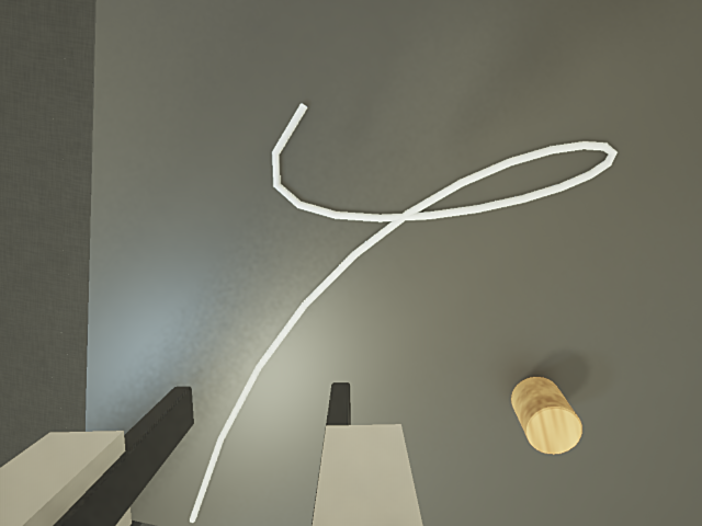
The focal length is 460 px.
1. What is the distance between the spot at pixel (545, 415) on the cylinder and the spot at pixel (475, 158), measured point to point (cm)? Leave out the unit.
12.9
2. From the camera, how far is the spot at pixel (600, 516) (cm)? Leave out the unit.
26.6
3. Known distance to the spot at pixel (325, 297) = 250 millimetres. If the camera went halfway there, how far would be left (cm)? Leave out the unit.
12.5
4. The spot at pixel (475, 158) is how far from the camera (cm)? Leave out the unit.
22.6
